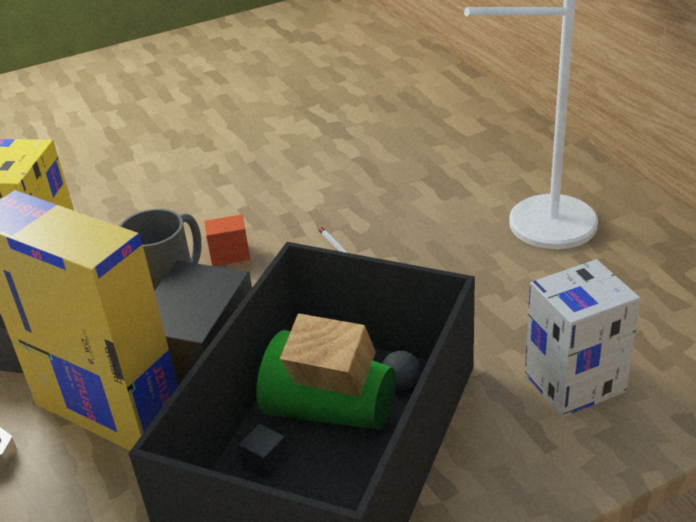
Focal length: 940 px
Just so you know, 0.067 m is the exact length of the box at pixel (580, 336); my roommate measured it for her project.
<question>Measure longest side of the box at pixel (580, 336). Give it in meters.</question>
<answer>0.067</answer>
